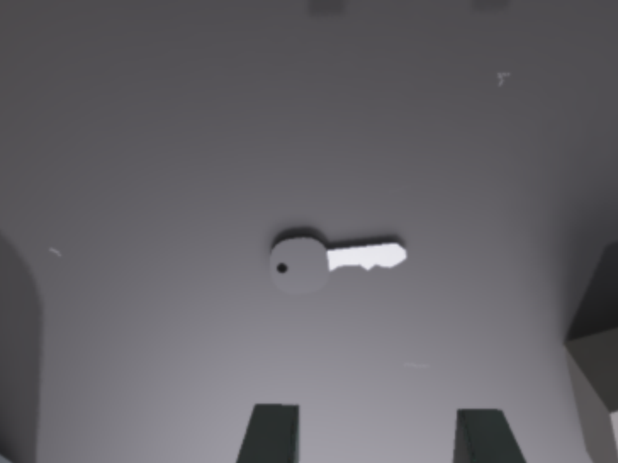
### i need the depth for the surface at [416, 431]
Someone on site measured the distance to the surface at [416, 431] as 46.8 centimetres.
46.8 centimetres

